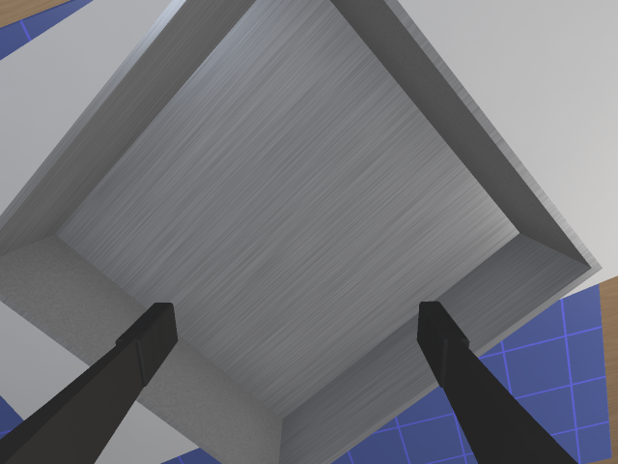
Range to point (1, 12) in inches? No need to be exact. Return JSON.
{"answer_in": 31}
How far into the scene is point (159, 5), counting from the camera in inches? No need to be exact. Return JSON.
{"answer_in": 9}
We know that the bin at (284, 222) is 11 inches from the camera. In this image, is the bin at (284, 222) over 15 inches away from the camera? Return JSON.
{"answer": false}
